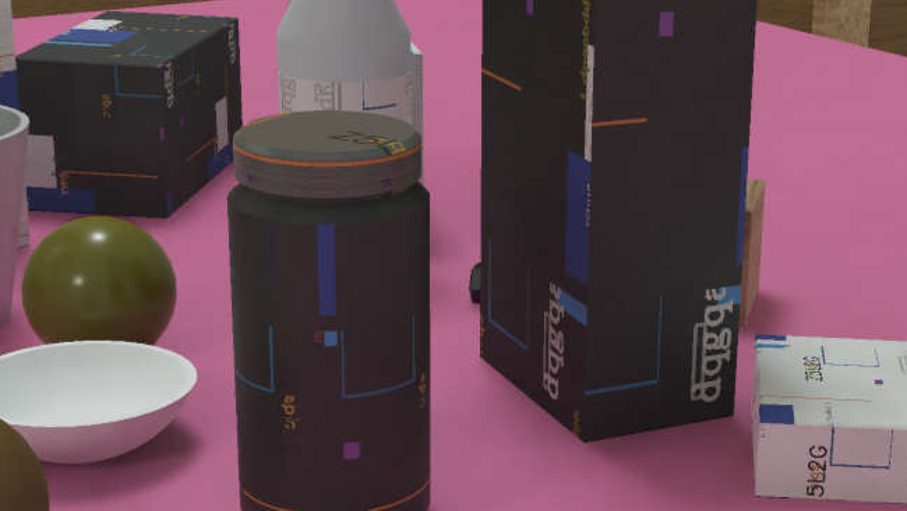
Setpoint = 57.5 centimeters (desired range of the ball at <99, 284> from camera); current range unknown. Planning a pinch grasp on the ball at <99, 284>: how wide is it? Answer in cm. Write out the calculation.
Distance ~ 68.2 cm
Edges: (23, 279), (175, 281)
Span in the image = sqrt((175 - 23)**2 + (281 - 279)**2) = 152 px
Focal length ~ 1830 px
Actual span = distance * span in the image / focal length = 68.2 * 152 / 1830 = 5.7 cm
